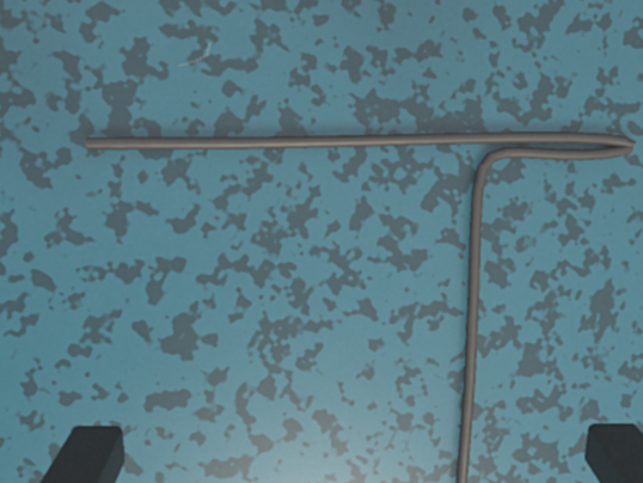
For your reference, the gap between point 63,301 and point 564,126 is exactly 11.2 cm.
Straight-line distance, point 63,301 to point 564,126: 11.2 cm.
